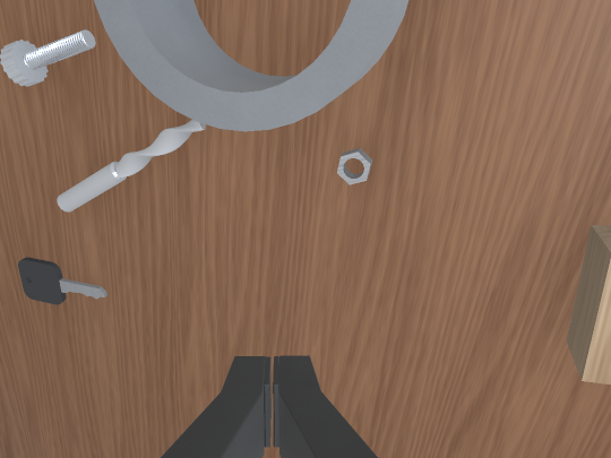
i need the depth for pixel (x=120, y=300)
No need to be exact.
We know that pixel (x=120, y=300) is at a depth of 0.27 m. 0.27 m
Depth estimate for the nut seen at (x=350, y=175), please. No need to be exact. 0.2 m
